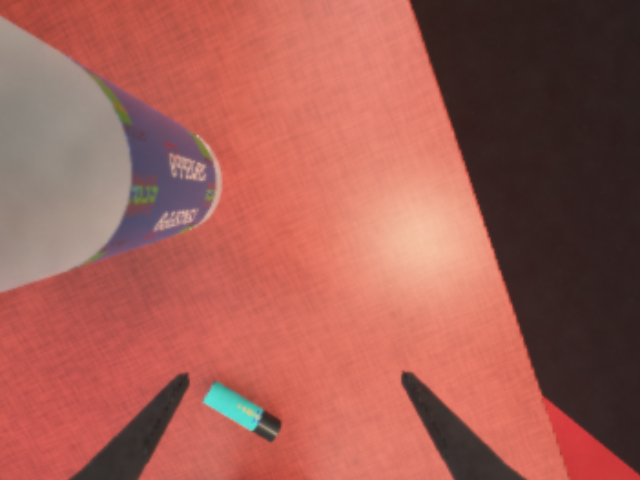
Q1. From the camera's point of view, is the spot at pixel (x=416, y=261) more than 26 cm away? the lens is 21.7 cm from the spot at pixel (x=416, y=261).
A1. no

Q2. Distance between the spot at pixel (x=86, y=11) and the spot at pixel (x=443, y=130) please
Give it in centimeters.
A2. 20.2 cm

